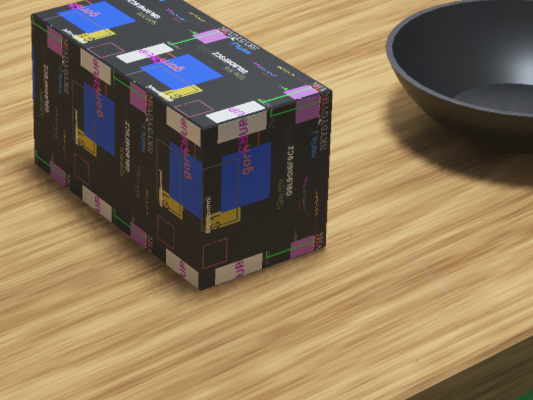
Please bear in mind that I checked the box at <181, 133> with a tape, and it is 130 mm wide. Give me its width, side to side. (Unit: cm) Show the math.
Actual size ≈ 13.0 cm (as stated)
There's nothing to calculate: the width is 13.0 cm.
